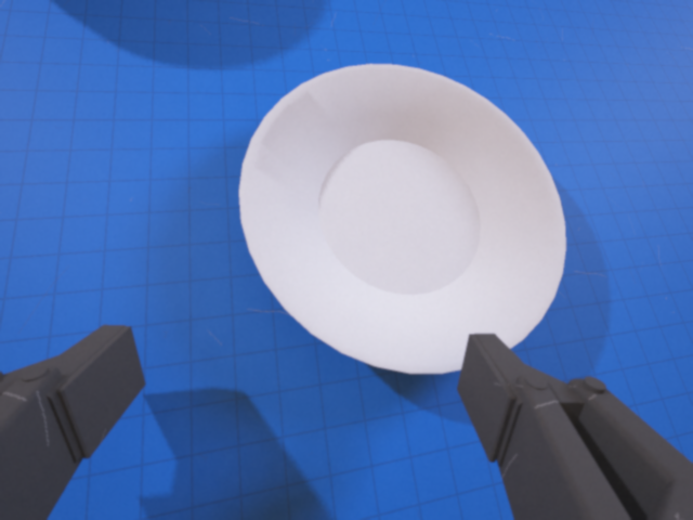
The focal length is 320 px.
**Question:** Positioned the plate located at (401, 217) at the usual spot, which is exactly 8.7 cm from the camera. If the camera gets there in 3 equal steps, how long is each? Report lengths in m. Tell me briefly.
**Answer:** Going by the figure you gave, it's 0.029 m.

